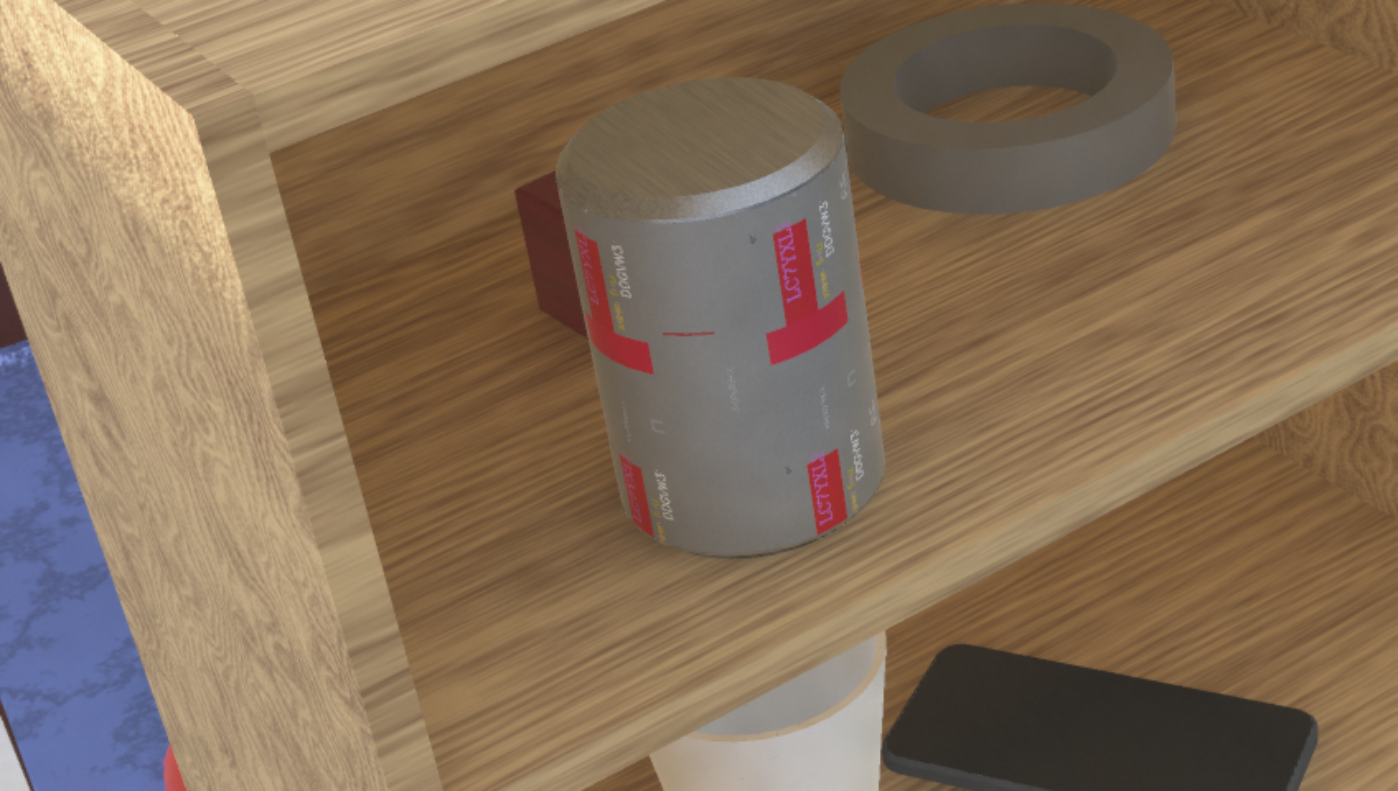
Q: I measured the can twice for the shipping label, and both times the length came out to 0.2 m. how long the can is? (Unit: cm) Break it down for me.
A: Real size: about 20.0 cm (as stated)
There's nothing to calculate: the length is 20.0 cm.
